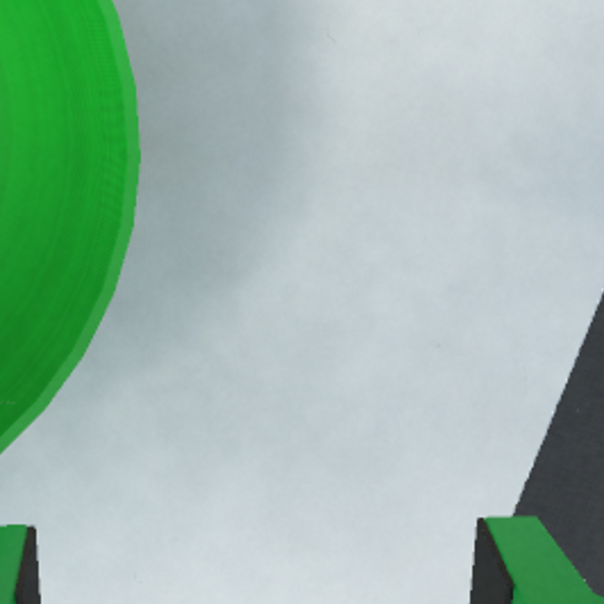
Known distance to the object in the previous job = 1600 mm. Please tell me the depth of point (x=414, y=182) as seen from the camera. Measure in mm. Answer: 346 mm
